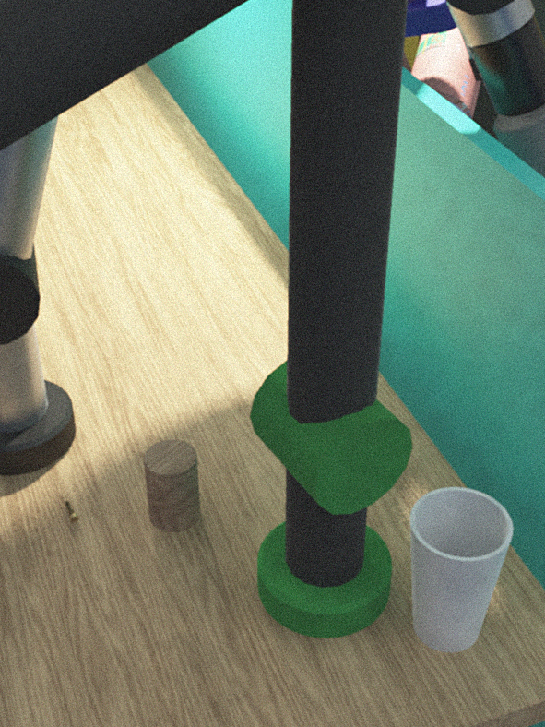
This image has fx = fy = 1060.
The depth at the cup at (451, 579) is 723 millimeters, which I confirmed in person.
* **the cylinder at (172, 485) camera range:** 845 millimeters
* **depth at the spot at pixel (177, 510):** 862 millimeters
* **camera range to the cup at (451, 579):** 723 millimeters
